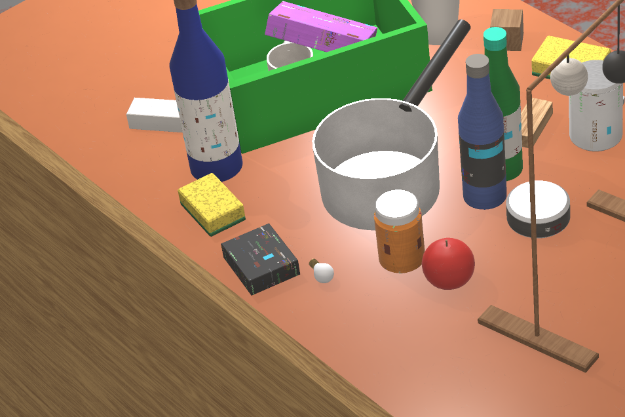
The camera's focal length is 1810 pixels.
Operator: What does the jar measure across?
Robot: about 0.06 m
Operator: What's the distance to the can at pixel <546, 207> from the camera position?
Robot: about 2.4 m
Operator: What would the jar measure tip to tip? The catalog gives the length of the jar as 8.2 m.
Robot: About 0.11 m, going by the photo. Is 8.2 m a typo?
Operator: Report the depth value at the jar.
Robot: about 2.33 m
